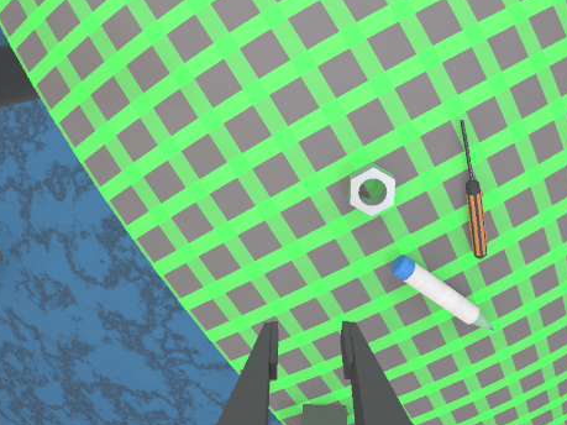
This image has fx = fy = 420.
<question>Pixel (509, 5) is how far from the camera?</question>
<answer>25.3 cm</answer>
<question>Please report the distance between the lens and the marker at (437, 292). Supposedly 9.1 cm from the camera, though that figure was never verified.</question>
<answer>32.2 cm</answer>
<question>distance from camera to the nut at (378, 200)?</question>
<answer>30.7 cm</answer>
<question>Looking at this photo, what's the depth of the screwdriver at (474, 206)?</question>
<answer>30 cm</answer>
